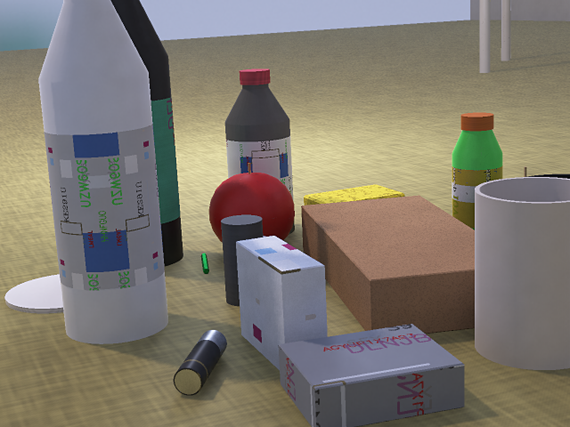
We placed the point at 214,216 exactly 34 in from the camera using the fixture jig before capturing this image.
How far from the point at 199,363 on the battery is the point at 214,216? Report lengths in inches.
From the point at 199,363 on the battery to the point at 214,216 it is 11.7 in.
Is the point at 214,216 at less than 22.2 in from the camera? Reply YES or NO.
NO
